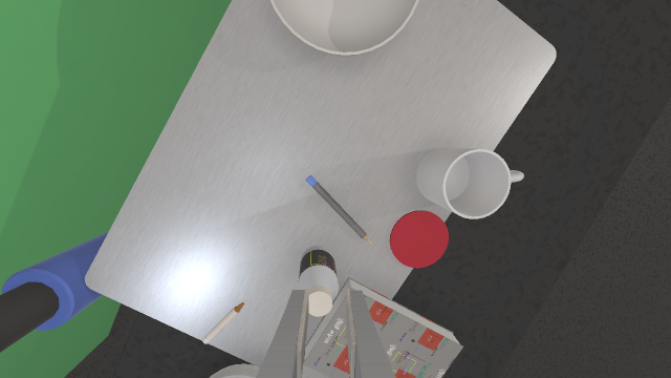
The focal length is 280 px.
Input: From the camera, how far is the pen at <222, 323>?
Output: 40.4 cm.
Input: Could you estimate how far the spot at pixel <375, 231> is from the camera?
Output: About 40.9 cm.
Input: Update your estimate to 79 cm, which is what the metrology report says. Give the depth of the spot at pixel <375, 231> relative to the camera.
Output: The depth is 79 cm.
